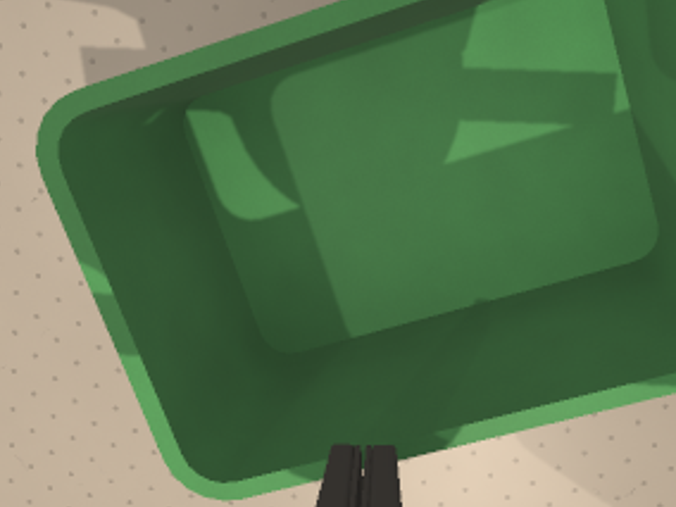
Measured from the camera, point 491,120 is 18 cm away.
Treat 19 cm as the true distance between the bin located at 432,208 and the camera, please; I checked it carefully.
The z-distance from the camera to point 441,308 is 20 cm.
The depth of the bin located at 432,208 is 19 cm.
